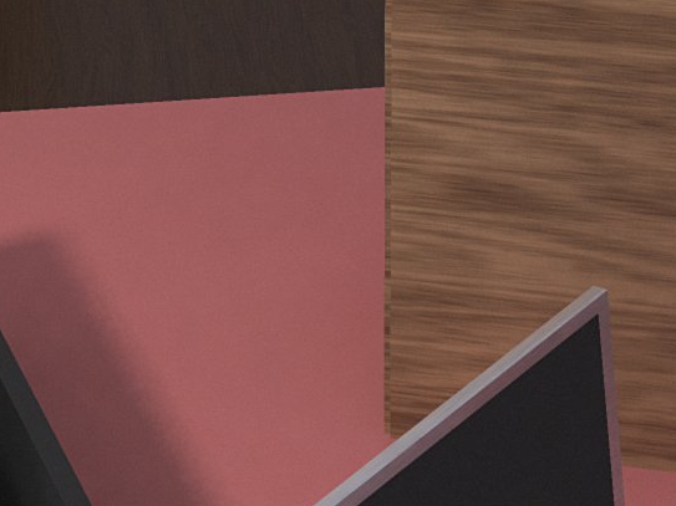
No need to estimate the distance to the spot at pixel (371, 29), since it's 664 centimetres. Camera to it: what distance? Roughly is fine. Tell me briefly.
664 centimetres.
